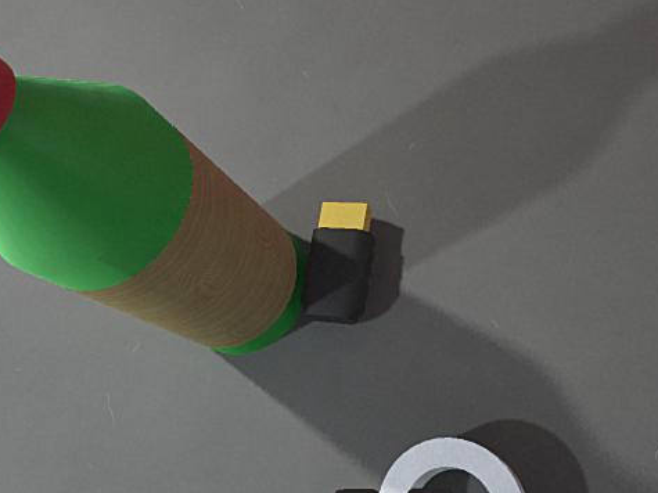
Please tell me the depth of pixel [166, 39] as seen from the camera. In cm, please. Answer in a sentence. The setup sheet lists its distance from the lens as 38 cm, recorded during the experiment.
The z-distance from the camera to pixel [166, 39] is 38 centimetres.
